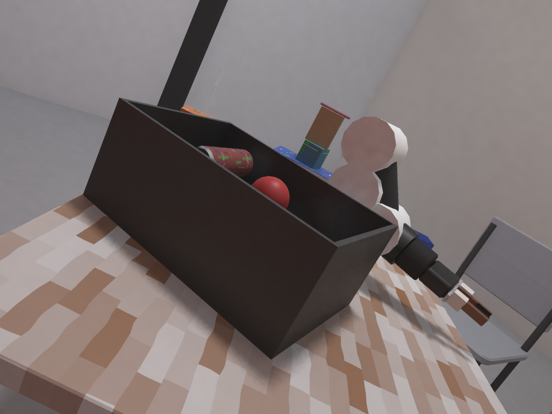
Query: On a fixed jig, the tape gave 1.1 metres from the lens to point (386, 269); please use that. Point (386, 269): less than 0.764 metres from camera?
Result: Nope
